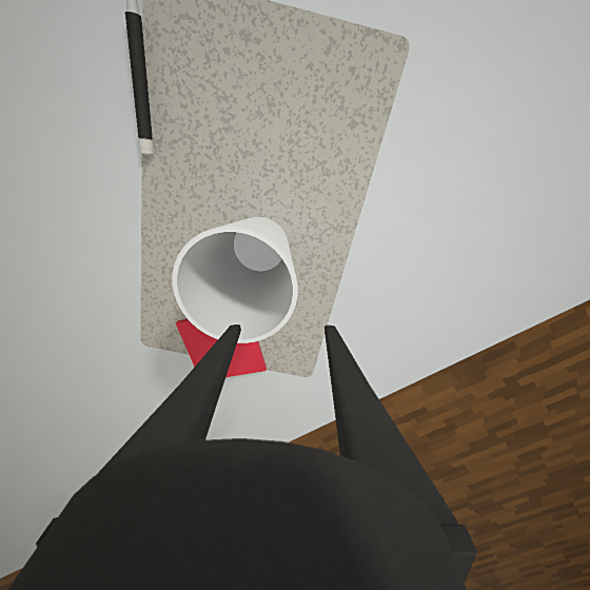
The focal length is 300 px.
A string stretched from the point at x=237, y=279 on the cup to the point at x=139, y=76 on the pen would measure 17 cm.
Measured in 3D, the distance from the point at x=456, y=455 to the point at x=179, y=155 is 153 cm.
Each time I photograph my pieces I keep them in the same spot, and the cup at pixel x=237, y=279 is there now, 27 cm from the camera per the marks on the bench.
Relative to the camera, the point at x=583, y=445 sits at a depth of 123 cm.
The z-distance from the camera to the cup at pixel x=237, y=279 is 27 cm.
